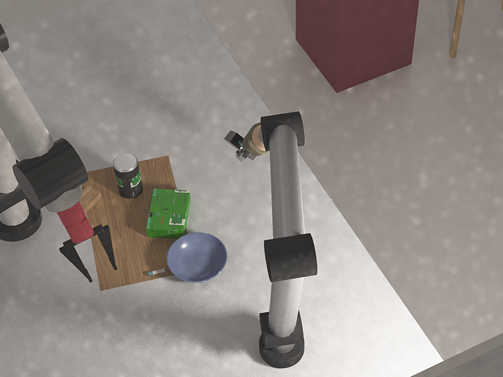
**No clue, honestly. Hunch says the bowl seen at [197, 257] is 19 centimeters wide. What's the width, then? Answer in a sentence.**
Edge to edge, the bowl seen at [197, 257] spans 15 centimeters.

